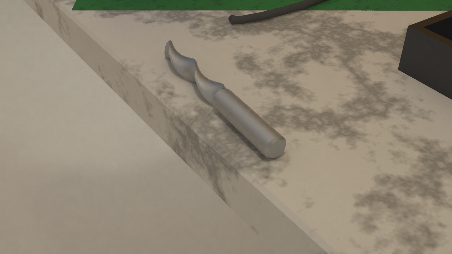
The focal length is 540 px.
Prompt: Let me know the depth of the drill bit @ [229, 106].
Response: 24.3 cm, roughly.

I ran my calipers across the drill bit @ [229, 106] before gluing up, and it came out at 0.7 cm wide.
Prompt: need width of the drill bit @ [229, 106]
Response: The stated value is 0.7 cm.

